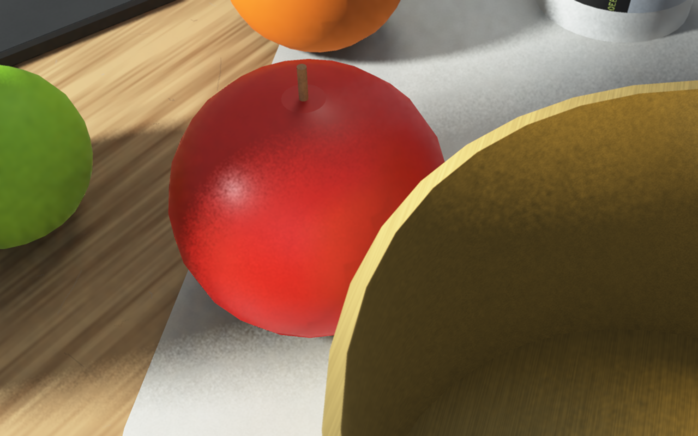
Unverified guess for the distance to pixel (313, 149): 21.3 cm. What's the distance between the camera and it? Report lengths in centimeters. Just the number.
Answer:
20.5
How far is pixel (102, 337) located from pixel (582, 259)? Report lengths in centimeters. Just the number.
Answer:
14.6
